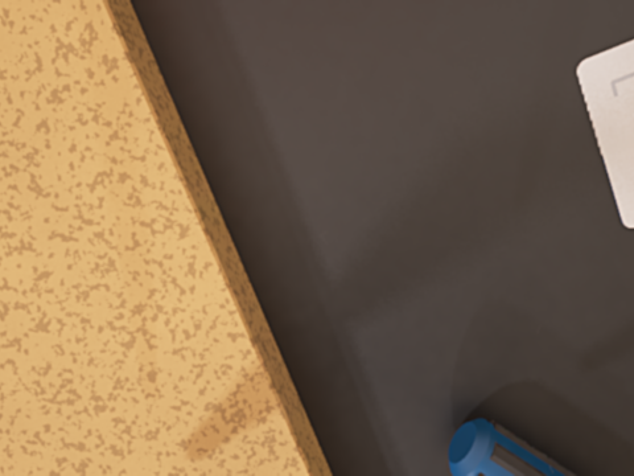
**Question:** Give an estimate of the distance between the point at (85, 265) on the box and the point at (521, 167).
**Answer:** Somewhere around 12.9 centimeters.

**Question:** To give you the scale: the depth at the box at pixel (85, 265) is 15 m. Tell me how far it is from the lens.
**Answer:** 15 m can't be right. It looks like about 15.2 centimeters.

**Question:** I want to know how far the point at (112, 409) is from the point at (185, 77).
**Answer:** My estimate is 9.8 centimeters.

